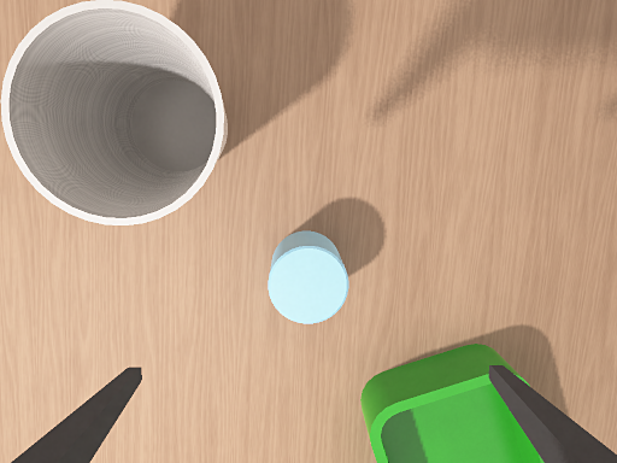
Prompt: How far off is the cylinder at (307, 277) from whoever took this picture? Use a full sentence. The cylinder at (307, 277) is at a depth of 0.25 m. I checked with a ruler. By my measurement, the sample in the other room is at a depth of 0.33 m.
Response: The range from the camera to the cylinder at (307, 277) is 0.25 m.

